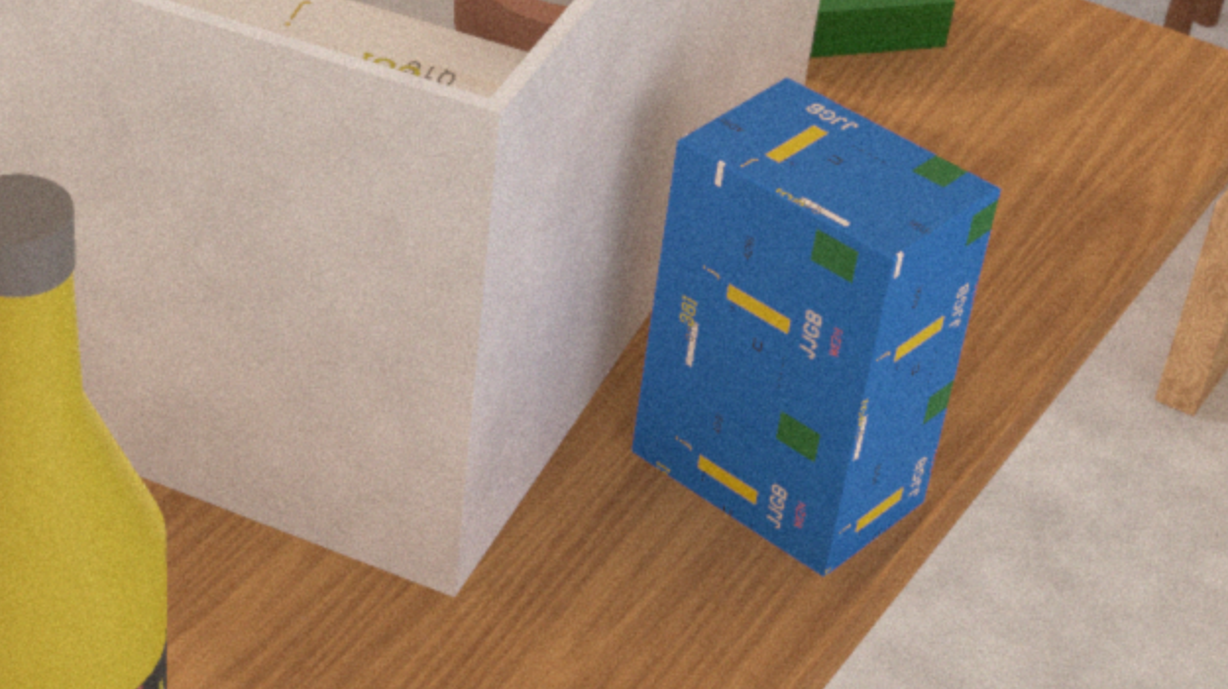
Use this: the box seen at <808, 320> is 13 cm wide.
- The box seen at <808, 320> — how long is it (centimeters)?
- 19 cm.
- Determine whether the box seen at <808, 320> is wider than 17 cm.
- No.
